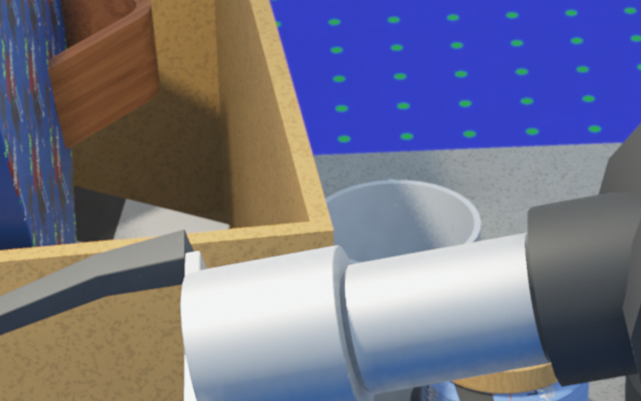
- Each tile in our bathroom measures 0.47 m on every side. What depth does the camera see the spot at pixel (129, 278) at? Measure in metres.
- That's 1.43 m.
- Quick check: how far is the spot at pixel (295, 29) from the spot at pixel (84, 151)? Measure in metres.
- The distance is about 1.68 m.
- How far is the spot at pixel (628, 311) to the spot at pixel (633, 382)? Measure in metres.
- I get 0.46 m.
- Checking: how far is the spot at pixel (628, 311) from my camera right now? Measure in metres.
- Depth: 1.33 m.
